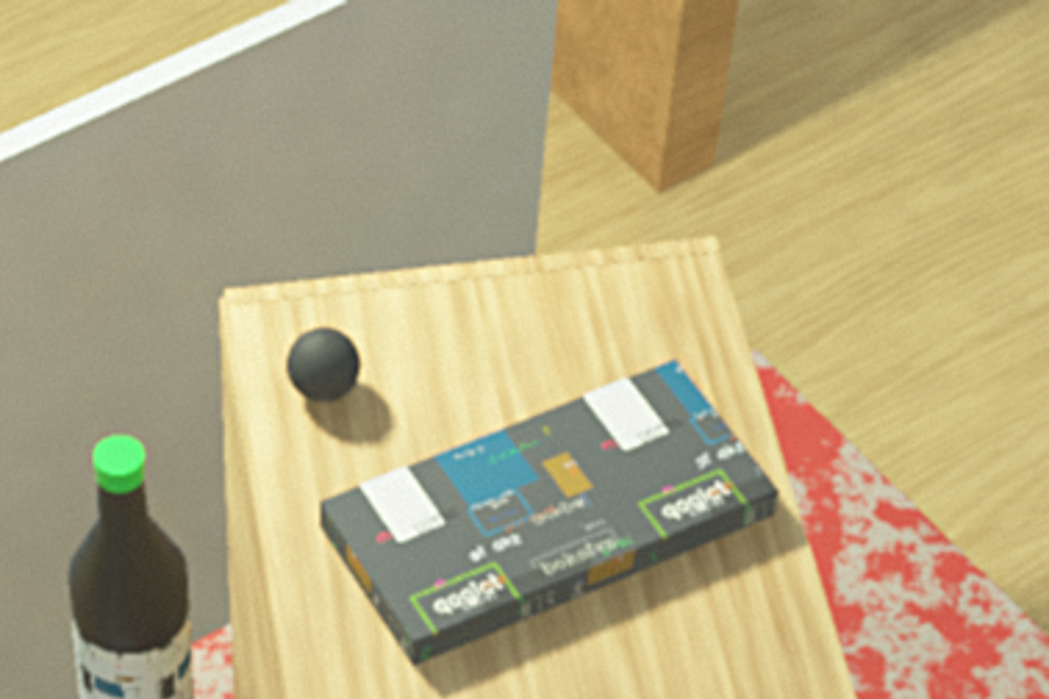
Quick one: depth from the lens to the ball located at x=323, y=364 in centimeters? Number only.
167

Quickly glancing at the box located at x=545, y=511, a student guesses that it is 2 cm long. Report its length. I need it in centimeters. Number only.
23

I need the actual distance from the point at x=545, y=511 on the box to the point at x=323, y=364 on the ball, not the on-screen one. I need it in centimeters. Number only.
15

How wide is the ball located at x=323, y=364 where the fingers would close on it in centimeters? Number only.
4

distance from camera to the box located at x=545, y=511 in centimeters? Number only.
162

